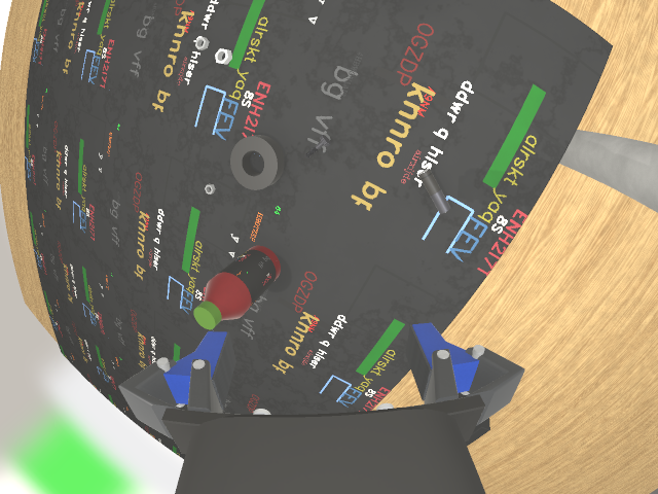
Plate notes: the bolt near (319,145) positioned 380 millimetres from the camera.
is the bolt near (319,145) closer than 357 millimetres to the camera No.
